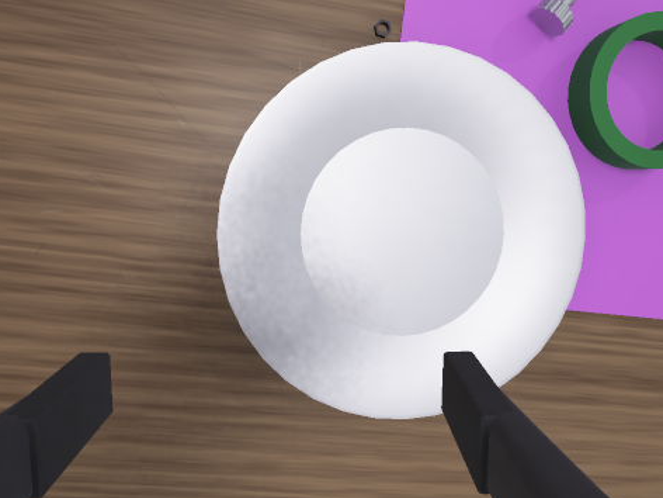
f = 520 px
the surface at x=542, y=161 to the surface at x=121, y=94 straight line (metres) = 0.266
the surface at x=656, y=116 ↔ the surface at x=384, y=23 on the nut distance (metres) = 0.202
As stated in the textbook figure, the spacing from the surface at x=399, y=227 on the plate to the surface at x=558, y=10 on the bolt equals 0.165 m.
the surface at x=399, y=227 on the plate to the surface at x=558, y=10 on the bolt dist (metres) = 0.165
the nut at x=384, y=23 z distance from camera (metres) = 0.318
